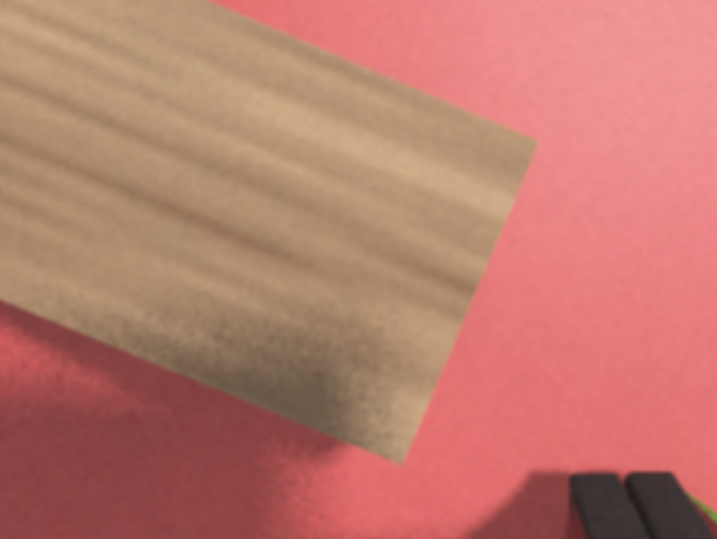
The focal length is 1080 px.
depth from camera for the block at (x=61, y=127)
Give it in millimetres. 125mm
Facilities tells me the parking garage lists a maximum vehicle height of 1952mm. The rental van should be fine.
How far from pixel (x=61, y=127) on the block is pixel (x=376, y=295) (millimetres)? 40mm
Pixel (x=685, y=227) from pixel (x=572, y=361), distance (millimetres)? 30mm
